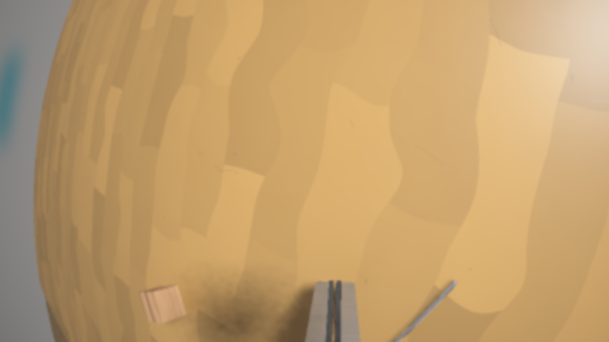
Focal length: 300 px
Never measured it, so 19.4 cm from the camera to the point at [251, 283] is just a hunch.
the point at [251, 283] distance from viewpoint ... 17.2 cm.
